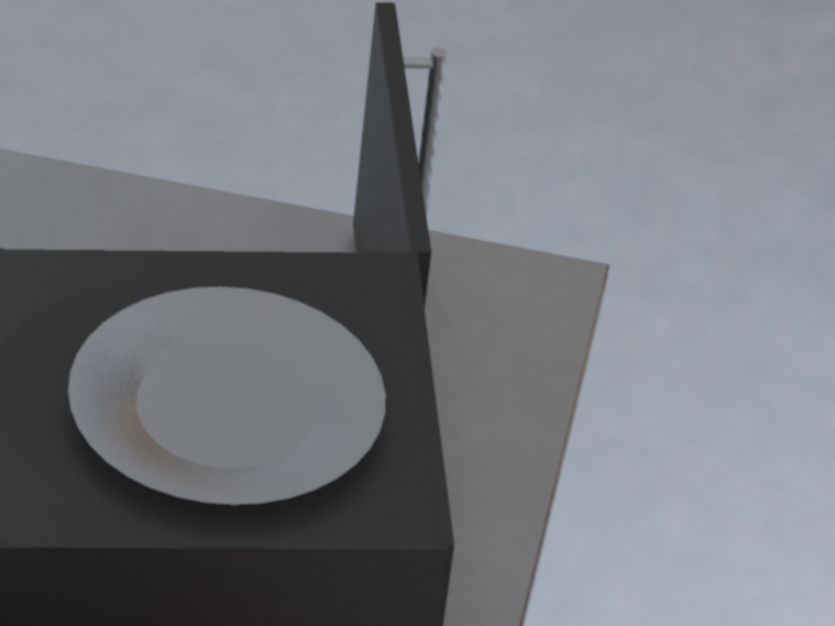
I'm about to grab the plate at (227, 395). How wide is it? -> I'd put it at 0.19 metres.
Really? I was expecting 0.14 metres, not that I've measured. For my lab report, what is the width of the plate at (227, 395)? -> Around 0.19 metres across.
